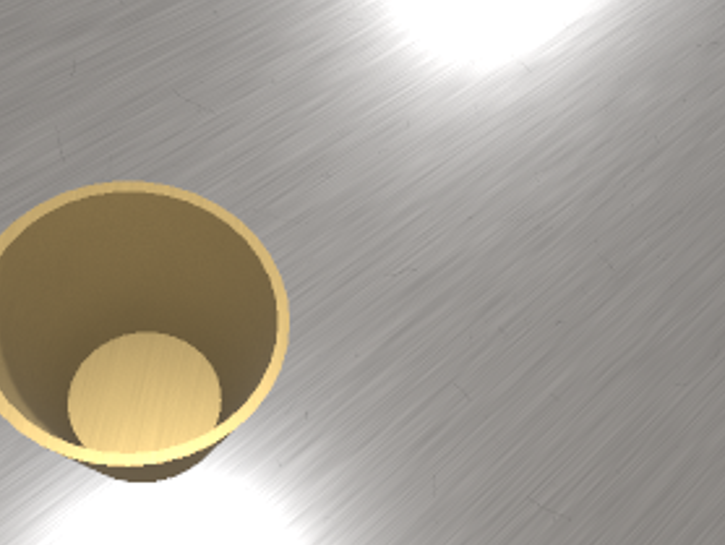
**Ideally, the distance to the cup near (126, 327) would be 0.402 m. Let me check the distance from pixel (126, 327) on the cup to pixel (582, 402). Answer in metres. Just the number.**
0.166

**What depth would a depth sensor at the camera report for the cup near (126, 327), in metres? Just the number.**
0.302

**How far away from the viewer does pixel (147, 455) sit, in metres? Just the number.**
0.216

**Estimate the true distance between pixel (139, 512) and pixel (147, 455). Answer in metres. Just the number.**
0.081

